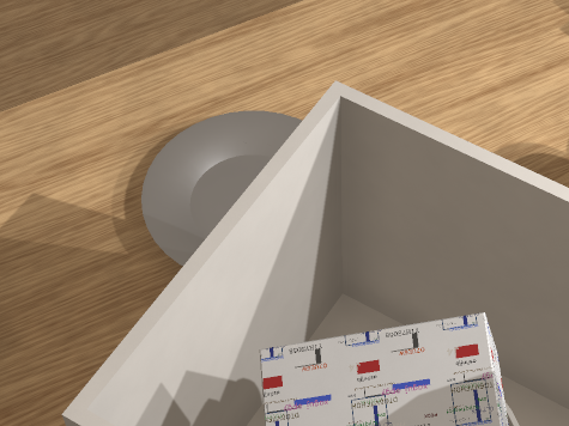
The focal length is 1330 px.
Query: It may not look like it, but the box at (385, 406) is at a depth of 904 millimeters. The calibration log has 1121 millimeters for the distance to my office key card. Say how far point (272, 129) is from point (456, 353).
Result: In the real scene, point (272, 129) and point (456, 353) are separated by 510 millimeters, point to point.
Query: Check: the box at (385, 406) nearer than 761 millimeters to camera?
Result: no
